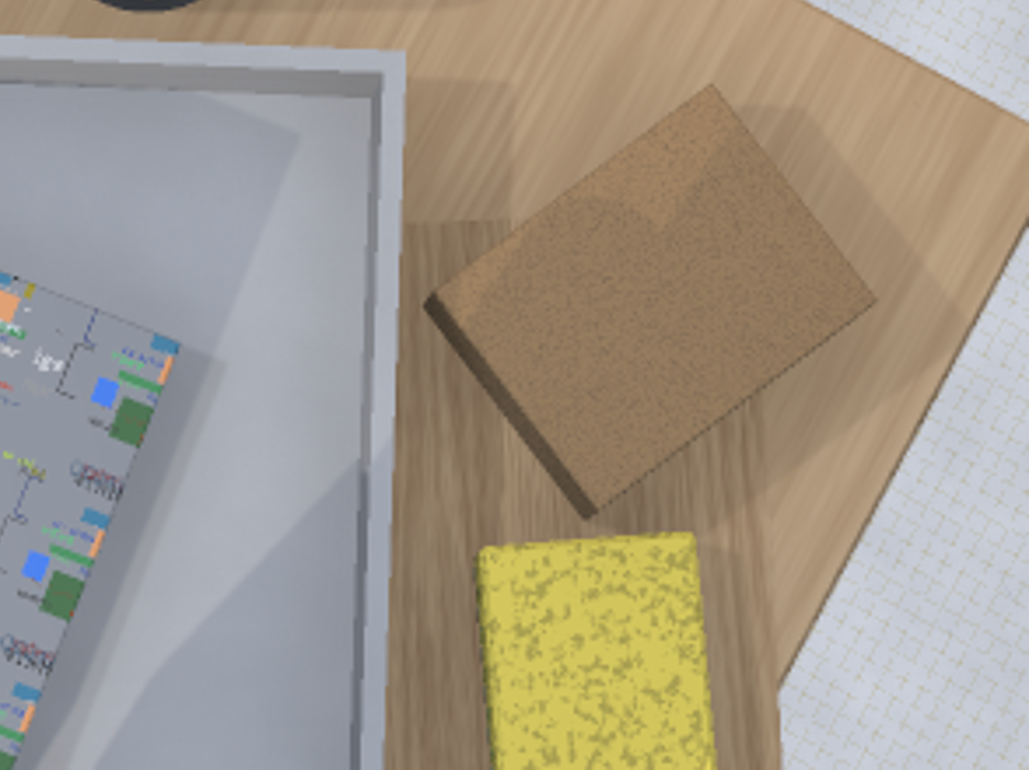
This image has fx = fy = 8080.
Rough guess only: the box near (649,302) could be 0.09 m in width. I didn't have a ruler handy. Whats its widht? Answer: 0.12 m
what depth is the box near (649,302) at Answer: 2.62 m
